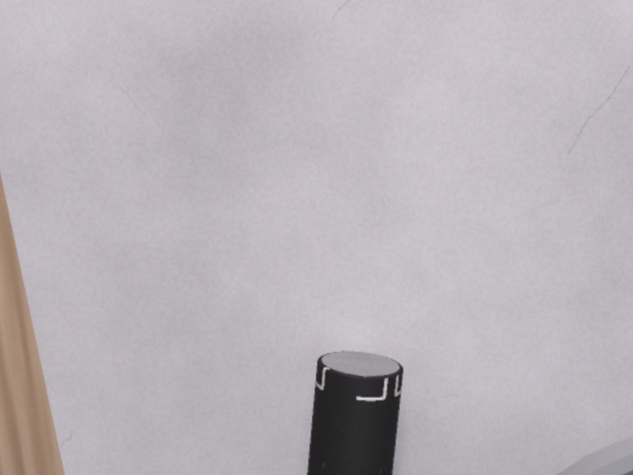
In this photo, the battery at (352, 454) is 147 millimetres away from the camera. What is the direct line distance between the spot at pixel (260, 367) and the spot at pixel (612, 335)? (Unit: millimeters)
67
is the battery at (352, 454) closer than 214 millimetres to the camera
yep
